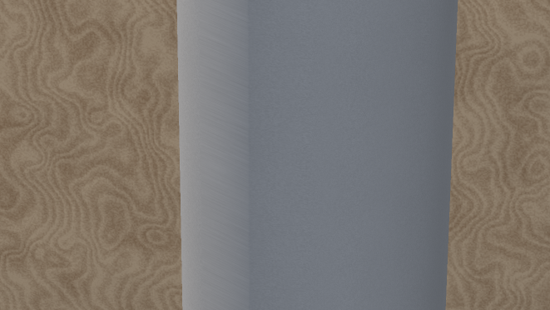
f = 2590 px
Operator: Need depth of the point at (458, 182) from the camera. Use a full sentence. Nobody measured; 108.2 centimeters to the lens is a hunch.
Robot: The depth of the point at (458, 182) is 131.1 centimeters.
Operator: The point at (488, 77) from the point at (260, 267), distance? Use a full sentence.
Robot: The Euclidean distance from the point at (488, 77) to the point at (260, 267) measures 61 centimeters.
